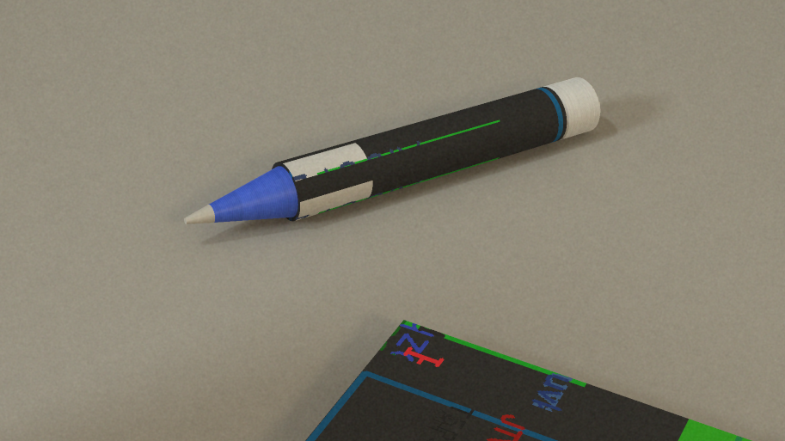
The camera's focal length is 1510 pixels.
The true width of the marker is 0.7 inches.
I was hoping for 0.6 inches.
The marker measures 0.7 inches across.
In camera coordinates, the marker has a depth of 17.8 inches.
